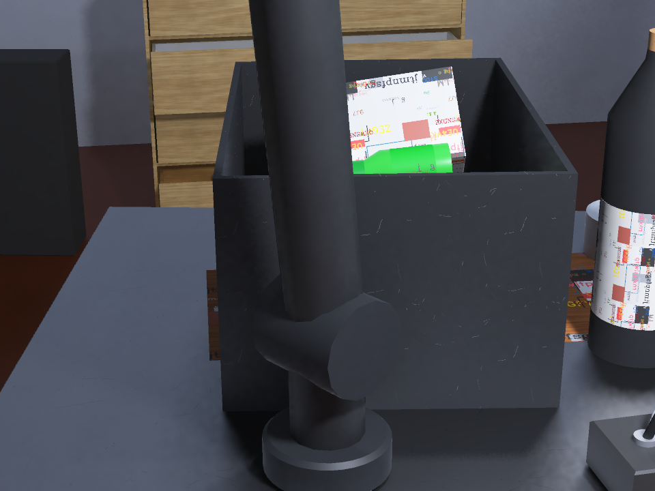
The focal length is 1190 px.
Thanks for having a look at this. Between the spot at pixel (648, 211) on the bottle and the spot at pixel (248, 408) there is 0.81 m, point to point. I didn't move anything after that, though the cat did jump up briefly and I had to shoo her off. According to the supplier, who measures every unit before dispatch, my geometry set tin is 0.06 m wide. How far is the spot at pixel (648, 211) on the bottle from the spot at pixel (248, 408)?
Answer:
0.81 m
